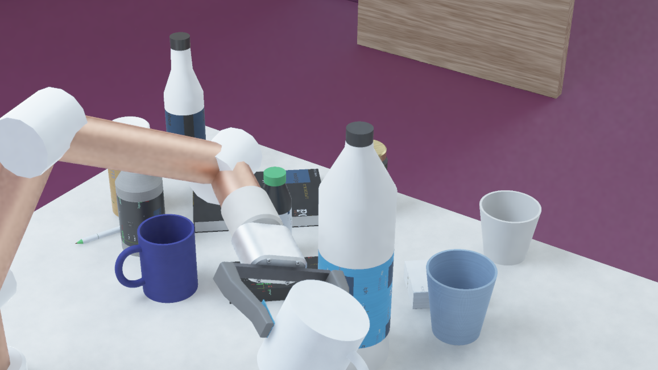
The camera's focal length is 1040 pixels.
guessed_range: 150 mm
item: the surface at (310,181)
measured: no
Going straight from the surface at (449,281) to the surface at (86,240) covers 520 mm.
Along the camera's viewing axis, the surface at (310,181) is 1592 mm out.
